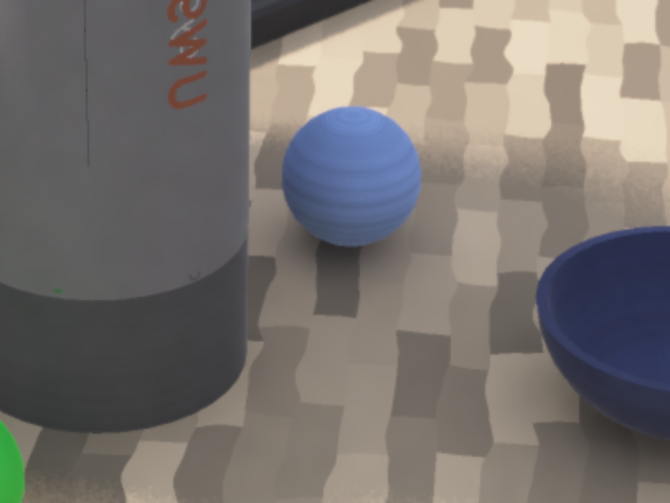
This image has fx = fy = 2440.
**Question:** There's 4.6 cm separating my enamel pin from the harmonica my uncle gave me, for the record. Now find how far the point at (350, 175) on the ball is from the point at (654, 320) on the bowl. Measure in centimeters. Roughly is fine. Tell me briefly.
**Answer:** Roughly 9 cm in a straight line.

